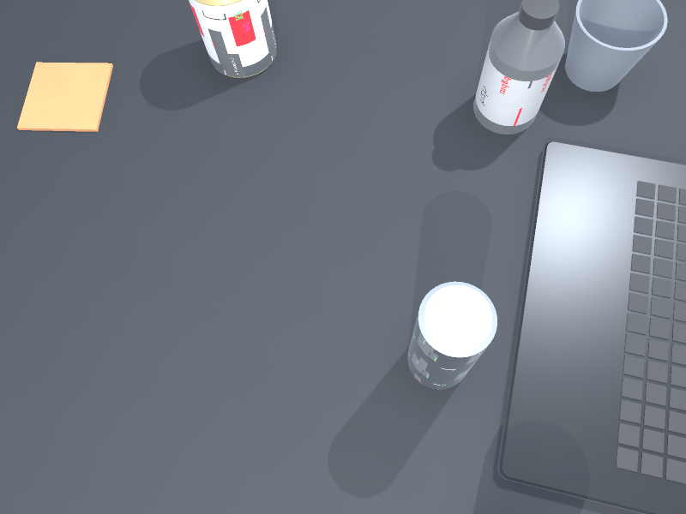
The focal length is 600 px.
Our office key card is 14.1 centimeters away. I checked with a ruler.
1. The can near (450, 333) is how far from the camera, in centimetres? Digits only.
40
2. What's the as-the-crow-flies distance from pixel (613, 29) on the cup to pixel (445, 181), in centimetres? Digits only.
23.8
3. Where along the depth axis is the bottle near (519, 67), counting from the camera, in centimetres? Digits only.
51.9
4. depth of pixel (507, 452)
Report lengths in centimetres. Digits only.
48.6
